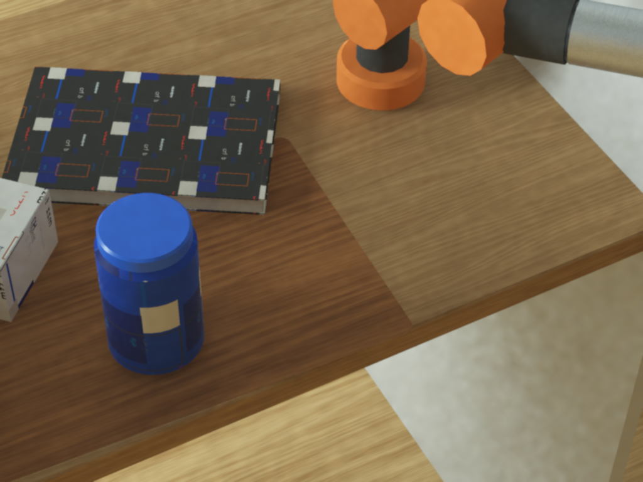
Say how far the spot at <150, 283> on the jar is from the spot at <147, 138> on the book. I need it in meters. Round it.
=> 0.28
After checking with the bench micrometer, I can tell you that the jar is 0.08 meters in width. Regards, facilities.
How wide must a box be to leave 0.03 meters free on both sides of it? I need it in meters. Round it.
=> 0.14
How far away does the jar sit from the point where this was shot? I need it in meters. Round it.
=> 1.19
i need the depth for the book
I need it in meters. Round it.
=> 1.44
